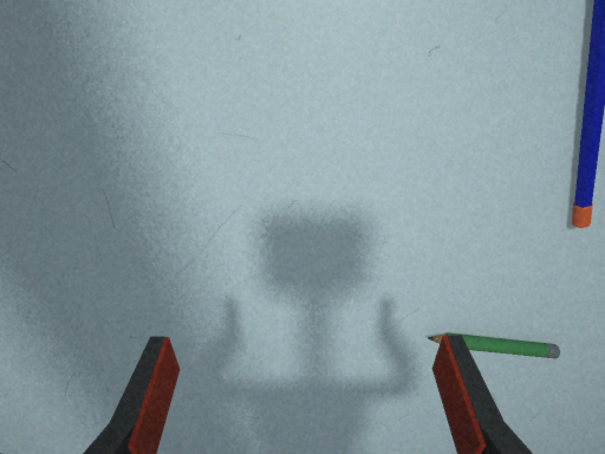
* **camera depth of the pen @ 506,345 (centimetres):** 24.8
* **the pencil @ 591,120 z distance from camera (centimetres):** 15.6
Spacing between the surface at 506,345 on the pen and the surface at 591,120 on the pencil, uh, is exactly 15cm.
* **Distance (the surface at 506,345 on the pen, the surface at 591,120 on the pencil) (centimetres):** 15
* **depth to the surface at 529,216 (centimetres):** 19.4
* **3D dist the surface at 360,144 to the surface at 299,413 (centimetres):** 23.3
